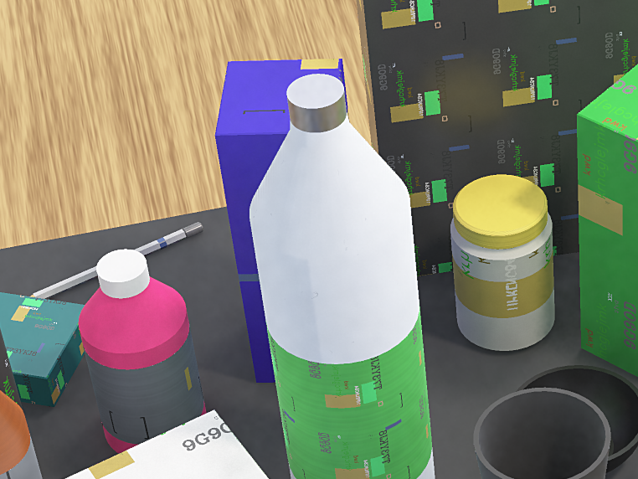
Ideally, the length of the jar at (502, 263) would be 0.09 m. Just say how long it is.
0.12 m
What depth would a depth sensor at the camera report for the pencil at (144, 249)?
1.48 m
